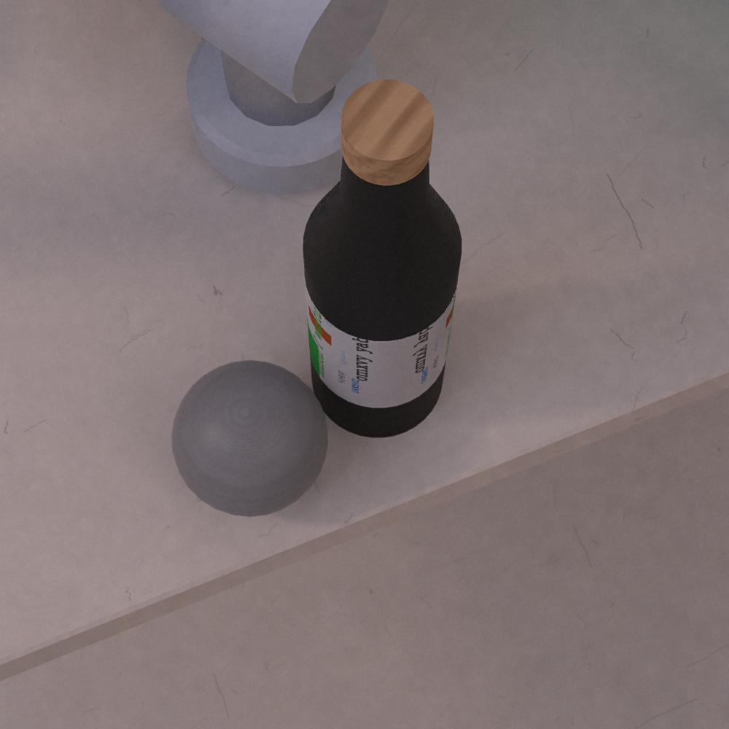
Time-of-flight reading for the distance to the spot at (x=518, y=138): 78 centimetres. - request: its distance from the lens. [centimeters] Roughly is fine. 78 centimetres
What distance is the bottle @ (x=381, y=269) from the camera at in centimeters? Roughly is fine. 58 centimetres
